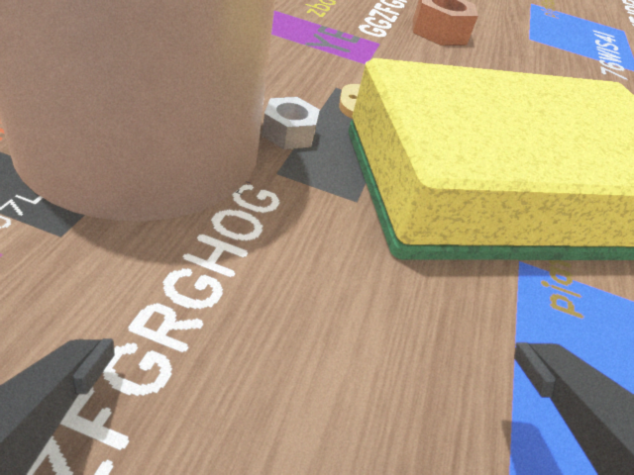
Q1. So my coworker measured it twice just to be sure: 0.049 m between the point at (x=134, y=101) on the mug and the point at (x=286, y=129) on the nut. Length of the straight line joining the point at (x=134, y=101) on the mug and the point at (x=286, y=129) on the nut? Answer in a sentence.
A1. The stated value is 0.049 m.

